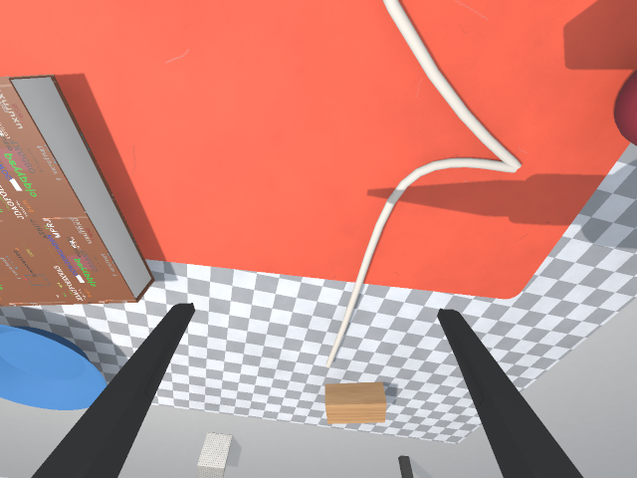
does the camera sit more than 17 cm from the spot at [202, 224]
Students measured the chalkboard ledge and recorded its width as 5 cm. Yes.
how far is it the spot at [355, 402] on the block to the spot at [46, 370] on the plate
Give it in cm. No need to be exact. The Euclidean distance from the spot at [355, 402] on the block to the spot at [46, 370] on the plate measures 37 cm.
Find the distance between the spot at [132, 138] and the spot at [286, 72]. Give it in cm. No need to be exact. A string stretched from the spot at [132, 138] to the spot at [286, 72] would measure 11 cm.
